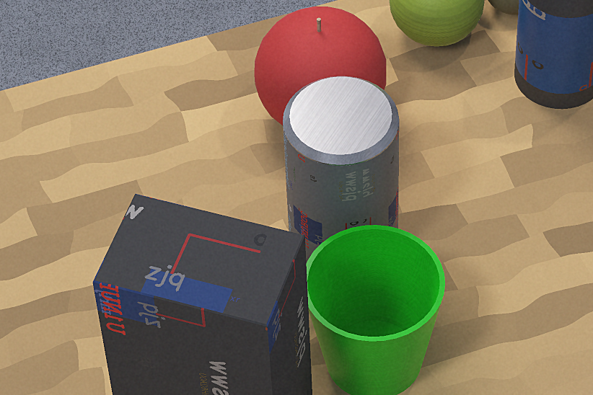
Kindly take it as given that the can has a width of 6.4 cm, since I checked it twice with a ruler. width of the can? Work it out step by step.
Physical size = 6.4 cm (given)
There's nothing to calculate: the width is 6.4 cm.
